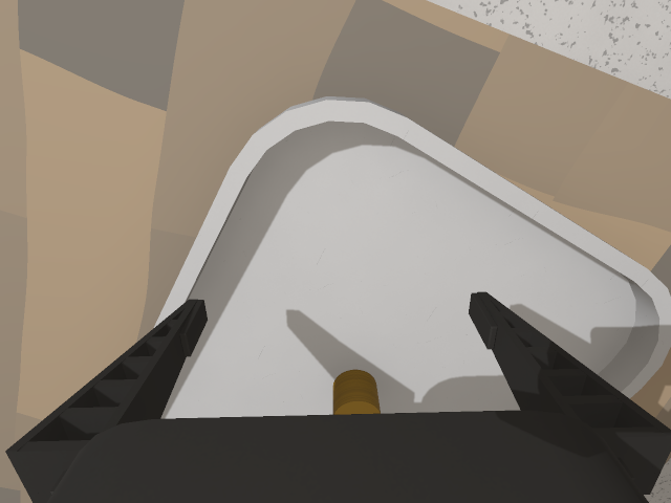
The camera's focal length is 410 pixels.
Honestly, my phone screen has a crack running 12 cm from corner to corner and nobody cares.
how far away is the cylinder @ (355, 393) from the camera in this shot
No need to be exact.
21 cm
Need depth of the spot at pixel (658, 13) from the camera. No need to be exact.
16 cm
